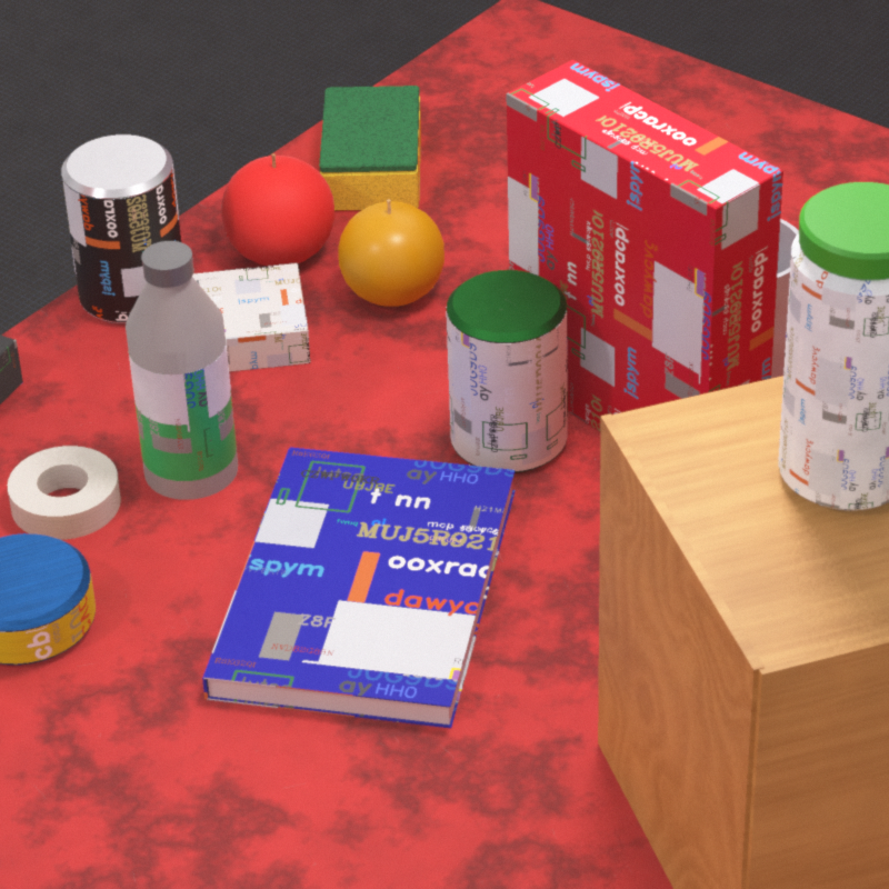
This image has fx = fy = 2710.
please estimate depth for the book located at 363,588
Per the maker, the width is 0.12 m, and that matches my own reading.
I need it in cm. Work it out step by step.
Actual size = 12.0 cm (given)
Endpoints: (243, 570), (485, 599)
Size in the image = √((485 - 243)² + (599 - 570)²) = 244 px
Depth = focal length · actual size / size in the image = 2710 · 12.0 / 244 = 133.3 cm
